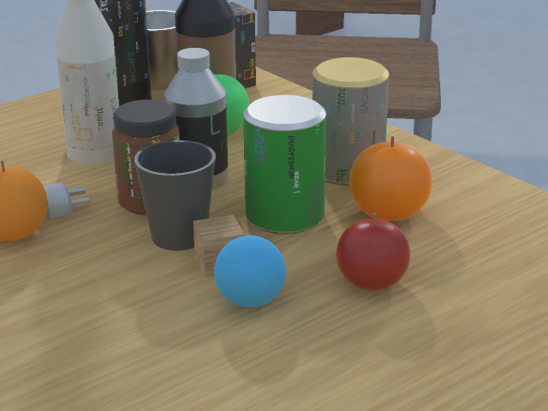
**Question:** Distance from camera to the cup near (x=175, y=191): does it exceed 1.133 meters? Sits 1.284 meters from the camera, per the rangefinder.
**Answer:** Yes

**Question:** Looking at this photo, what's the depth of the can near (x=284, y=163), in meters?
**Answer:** About 1.317 meters

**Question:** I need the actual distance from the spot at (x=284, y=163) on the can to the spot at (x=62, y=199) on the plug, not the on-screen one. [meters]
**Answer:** About 0.294 meters

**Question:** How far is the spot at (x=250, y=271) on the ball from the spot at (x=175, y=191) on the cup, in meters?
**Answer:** About 0.165 meters

